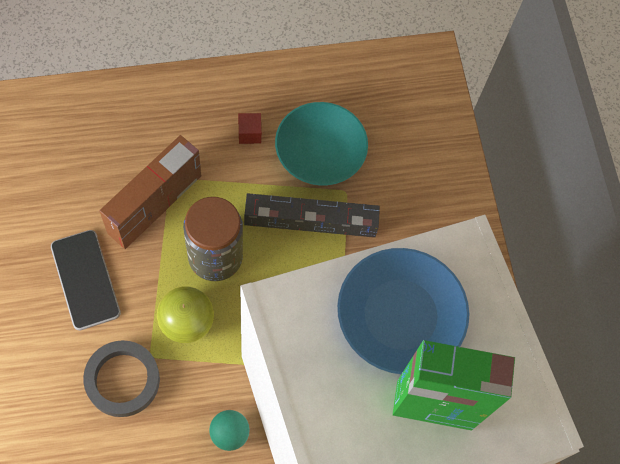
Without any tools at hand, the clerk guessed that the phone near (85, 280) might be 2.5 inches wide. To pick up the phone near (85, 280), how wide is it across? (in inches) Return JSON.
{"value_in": 2.8}
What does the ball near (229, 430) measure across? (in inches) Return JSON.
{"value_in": 2.2}
